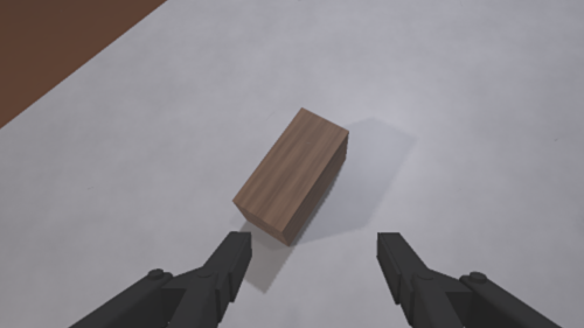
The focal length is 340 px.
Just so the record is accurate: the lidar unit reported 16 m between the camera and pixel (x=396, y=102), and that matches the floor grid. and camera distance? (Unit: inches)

Roughly 16.4 inches. The 16 m figure must have the wrong number or unit.

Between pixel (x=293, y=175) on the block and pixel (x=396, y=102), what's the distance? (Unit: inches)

7.1 inches.

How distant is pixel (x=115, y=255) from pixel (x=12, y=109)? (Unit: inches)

54.4 inches.

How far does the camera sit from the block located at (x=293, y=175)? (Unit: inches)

12.5 inches.

